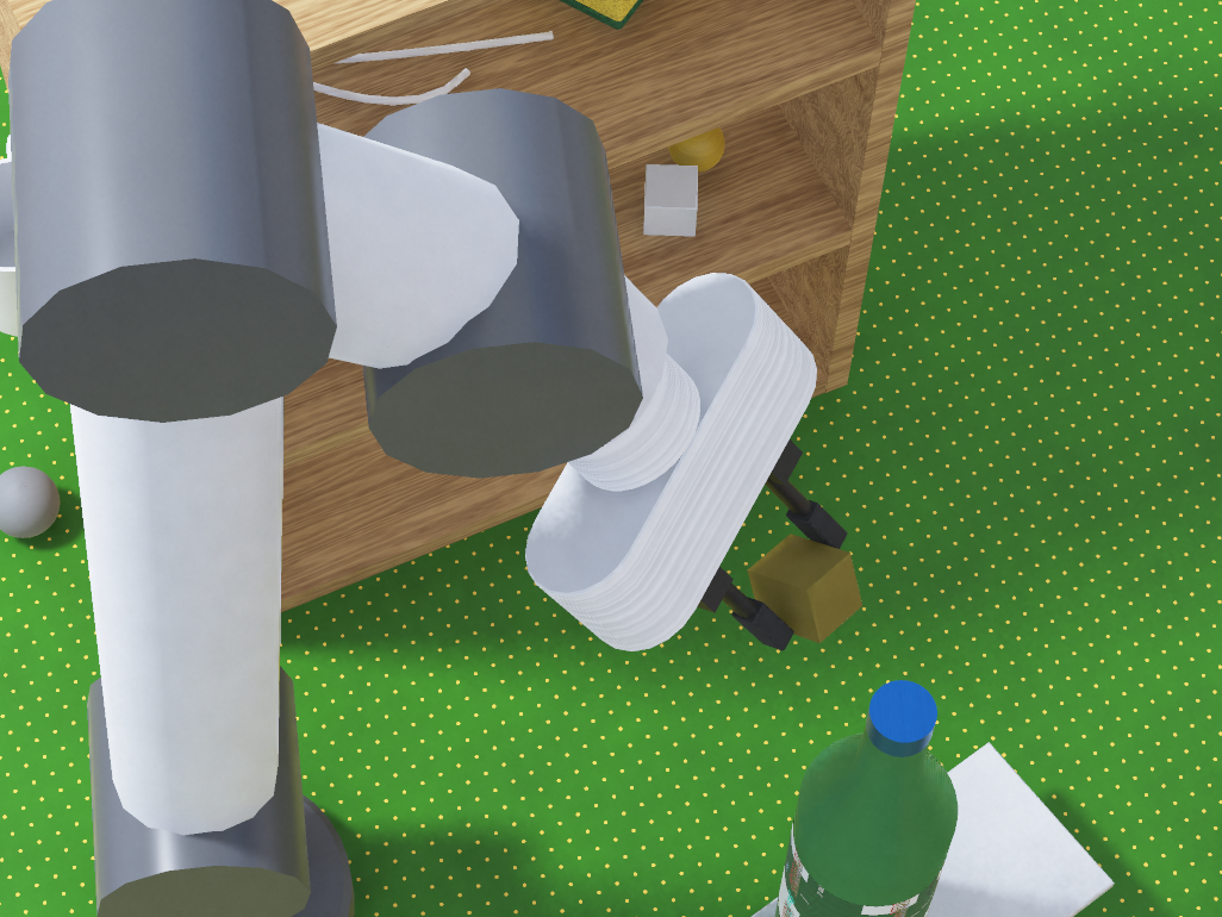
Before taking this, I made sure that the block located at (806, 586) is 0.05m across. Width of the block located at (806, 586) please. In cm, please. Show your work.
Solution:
Physical size = 5.0 cm (given)
Answer: 5.0 cm
